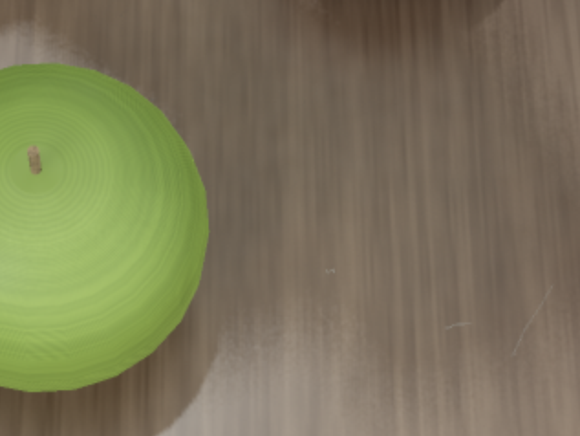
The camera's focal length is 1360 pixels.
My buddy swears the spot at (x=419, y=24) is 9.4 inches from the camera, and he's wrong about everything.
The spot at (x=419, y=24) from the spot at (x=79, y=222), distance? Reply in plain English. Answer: My estimate is 5.8 inches.
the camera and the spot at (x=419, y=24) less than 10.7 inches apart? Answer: nope
